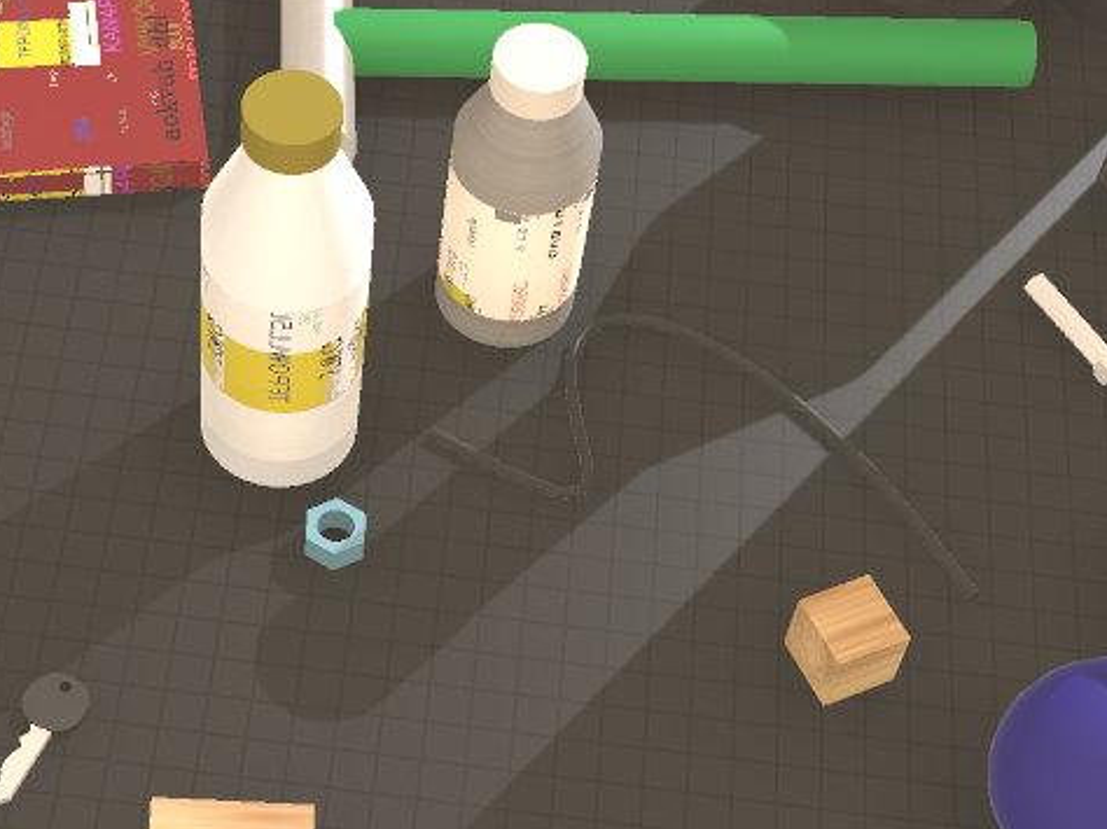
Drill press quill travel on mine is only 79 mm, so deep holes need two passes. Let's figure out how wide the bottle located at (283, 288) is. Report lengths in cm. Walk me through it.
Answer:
Depth: about 80.3 cm
Endpoints: (202, 277), (367, 277)
Apparent size = 367 - 202 = 165 px
Focal length: about 2620 px
Real size = depth * apparent size / focal length = 80.3 * 165 / 2620 = 5.1 cm
